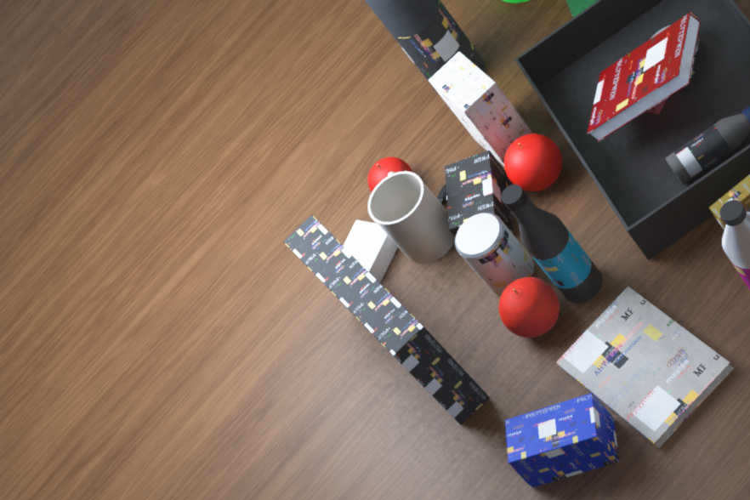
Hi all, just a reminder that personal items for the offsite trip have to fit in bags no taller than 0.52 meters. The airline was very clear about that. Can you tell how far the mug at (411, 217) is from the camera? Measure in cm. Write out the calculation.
Physical size ≈ 8.6 cm
Endpoints: (390, 237), (435, 197)
Apparent size = √((435 - 390)² + (237 - 197)²) = 60 px
Focal length ≈ 2010 px
Depth = focal length · physical size / apparent size = 2010 · 8.6 / 60 = 288.1 cm
